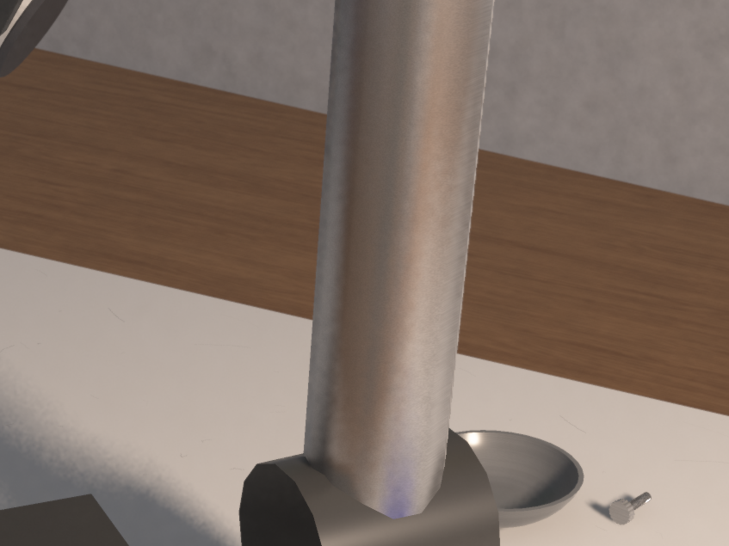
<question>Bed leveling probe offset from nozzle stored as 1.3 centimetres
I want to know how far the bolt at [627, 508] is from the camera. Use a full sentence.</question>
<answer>The bolt at [627, 508] is at a depth of 107.7 centimetres.</answer>
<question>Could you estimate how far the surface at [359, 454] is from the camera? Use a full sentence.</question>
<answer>The camera is separated from the surface at [359, 454] by 80.7 centimetres.</answer>
